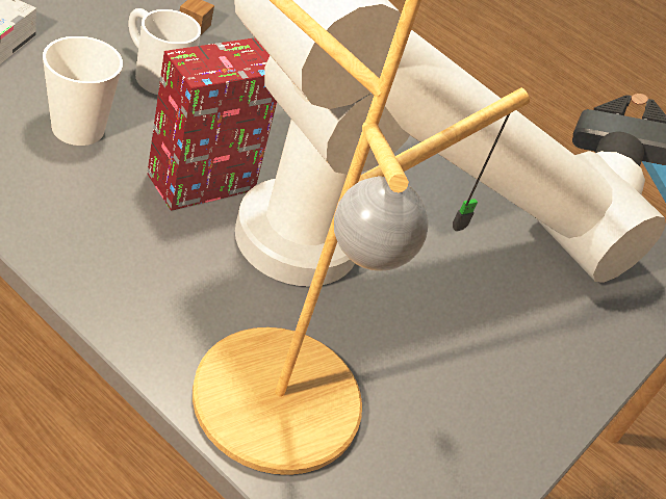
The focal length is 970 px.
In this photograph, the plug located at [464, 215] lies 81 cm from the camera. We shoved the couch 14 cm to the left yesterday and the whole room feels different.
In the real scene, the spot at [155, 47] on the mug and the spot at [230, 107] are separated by 20.3 cm, point to point.
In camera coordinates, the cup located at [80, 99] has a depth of 100.3 cm.
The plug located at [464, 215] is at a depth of 81 cm.
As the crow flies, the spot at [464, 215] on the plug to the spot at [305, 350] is 21.3 cm.
